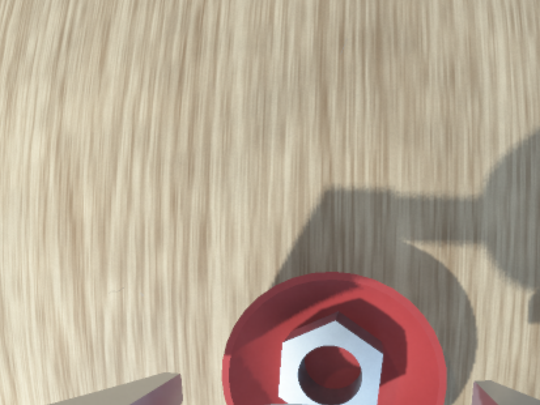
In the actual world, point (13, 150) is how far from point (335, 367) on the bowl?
Approx. 20.2 centimeters
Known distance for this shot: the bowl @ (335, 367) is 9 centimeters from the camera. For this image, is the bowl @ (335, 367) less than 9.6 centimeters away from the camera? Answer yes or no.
Yes
